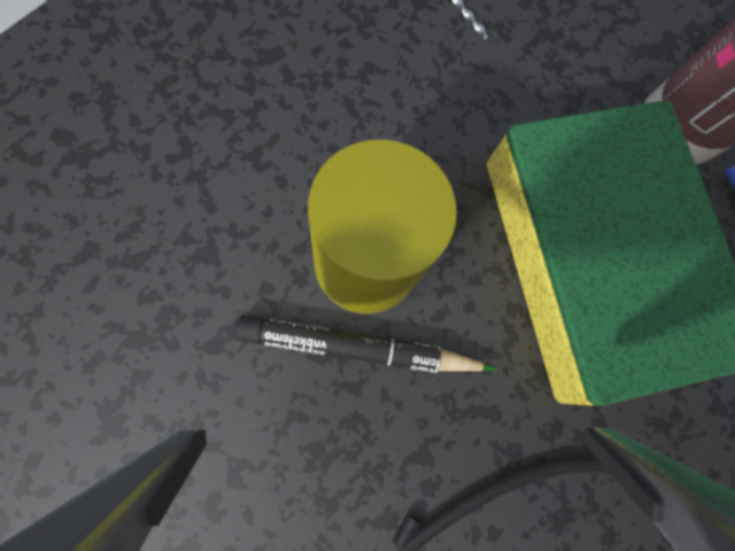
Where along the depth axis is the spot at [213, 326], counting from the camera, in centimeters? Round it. Close to 20 centimetres.
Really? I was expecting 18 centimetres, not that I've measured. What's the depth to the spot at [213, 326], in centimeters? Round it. I'd say 20 centimetres.
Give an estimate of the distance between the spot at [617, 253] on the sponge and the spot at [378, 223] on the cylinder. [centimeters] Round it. Roughly 10 centimetres.
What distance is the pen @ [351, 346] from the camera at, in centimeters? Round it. 19 centimetres, roughly.
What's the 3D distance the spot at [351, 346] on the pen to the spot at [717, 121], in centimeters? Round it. My estimate is 18 centimetres.
